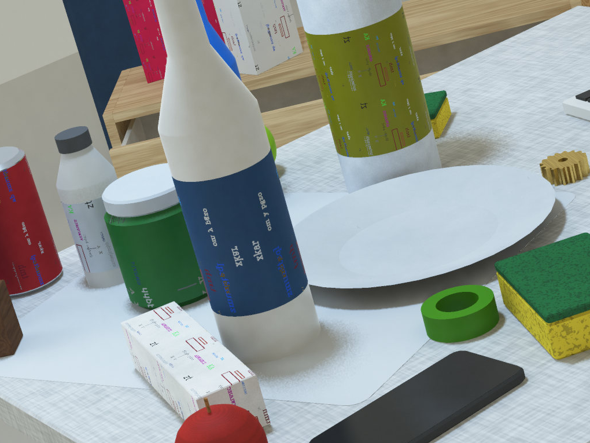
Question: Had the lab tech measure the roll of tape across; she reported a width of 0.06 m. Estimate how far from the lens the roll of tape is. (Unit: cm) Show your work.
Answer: Actual size = 6.0 cm (from the question)
Edges: (424, 322), (495, 304)
Size in the image = sqrt((495 - 424)^2 + (322 - 304)^2) = 73 px
Focal length ≈ 1850 px
Distance = focal length * actual size / size in the image = 1850 * 6.0 / 73 = 152.1 cm
